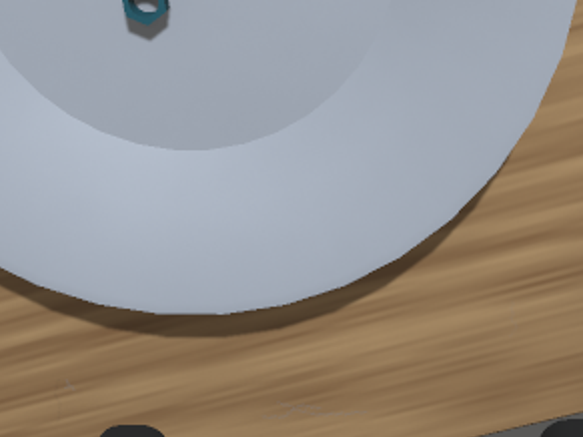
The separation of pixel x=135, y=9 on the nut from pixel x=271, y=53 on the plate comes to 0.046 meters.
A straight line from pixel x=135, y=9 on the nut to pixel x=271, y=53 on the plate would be 0.046 meters long.
